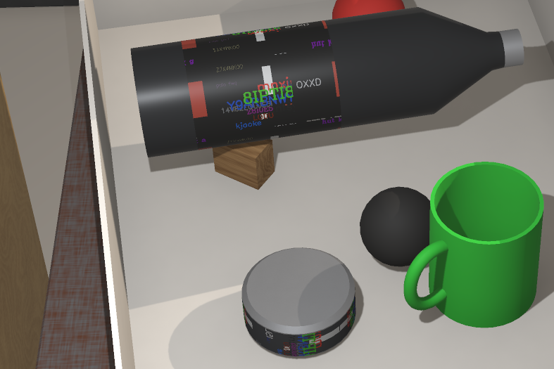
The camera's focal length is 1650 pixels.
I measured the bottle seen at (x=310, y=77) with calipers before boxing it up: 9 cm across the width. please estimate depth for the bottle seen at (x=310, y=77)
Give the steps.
Actual size ≈ 9.0 cm (as stated)
Opposite edges: (322, 20), (338, 128)
Size in pixels = √((338 - 322)² + (128 - 20)²) = 109 px
Distance from the camera = focal length × actual size / size in pixels = 1650 × 9.0 / 109 = 136.2 cm
